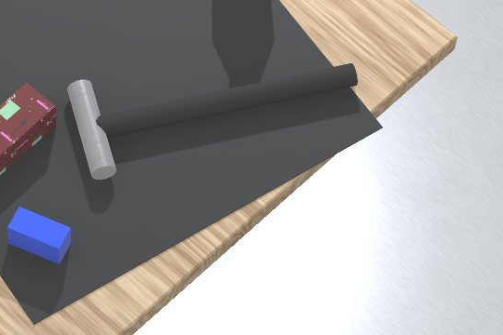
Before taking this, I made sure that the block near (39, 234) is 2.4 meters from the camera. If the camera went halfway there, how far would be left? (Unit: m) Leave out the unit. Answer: 1.2
